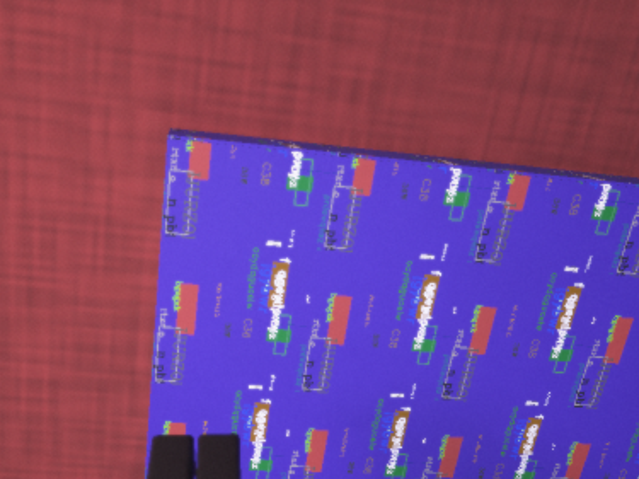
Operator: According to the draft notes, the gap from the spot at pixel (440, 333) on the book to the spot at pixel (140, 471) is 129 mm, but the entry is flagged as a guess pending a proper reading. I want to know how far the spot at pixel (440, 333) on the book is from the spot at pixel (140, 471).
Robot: 140 mm
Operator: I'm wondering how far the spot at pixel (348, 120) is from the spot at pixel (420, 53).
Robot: 34 mm
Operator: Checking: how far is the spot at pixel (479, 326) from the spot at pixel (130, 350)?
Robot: 134 mm
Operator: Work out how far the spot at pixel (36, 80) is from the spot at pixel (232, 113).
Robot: 69 mm
